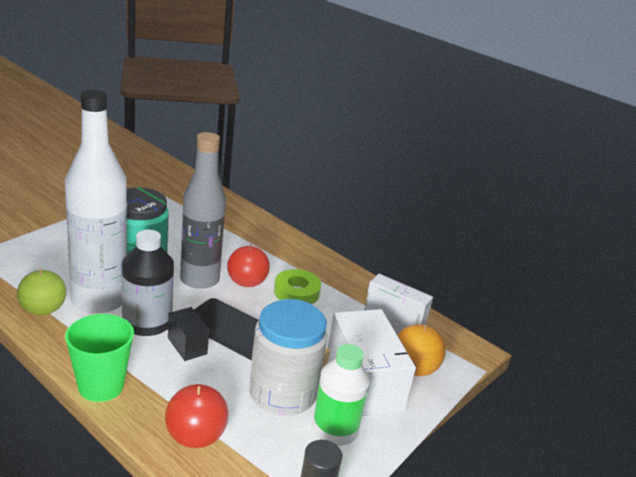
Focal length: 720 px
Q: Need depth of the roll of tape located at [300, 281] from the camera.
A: 1.104 m.
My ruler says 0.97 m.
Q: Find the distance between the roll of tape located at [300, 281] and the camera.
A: 0.97 m.
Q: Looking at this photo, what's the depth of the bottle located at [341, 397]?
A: 0.705 m.
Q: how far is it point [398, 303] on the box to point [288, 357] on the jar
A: 0.205 m.
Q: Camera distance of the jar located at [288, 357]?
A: 0.718 m.
